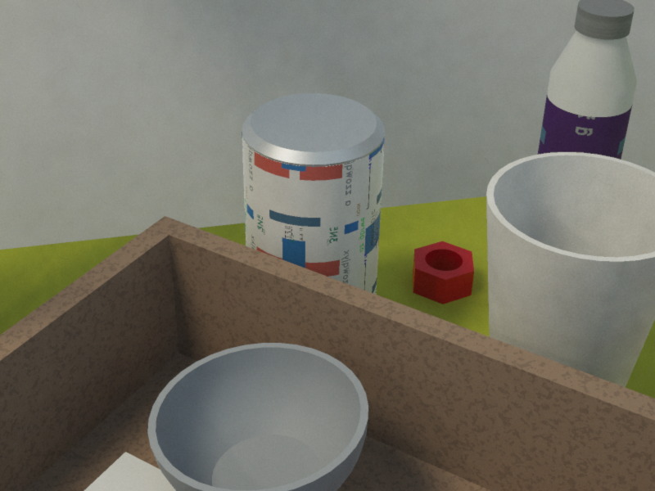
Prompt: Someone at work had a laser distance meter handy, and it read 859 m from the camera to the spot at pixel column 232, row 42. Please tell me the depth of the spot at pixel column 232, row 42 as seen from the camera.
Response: I think there's been a mix-up: it looks like 859 millimetres, not 859 m.

